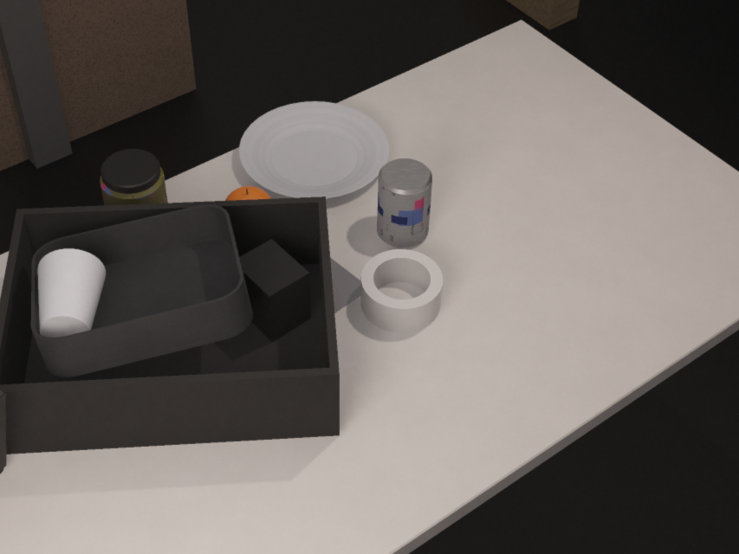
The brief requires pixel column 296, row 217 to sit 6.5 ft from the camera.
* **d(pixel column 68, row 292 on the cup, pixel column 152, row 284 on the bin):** 0.4 ft
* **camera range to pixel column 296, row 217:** 5.1 ft
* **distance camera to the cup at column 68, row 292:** 4.5 ft
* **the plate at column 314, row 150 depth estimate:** 5.9 ft
